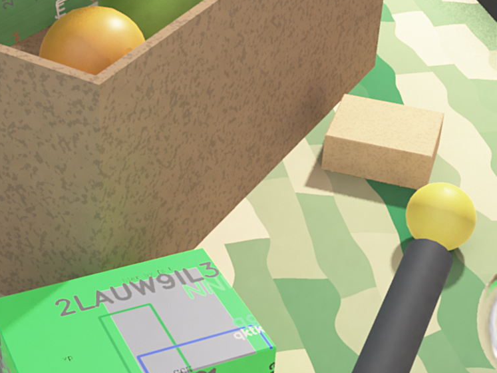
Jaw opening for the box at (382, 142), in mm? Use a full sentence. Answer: The box at (382, 142) measures 74mm across.
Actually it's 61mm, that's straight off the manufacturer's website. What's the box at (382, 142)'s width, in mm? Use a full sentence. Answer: Edge to edge, the box at (382, 142) spans 61mm.
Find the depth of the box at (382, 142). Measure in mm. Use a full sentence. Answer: In camera coordinates, the box at (382, 142) has a depth of 618mm.
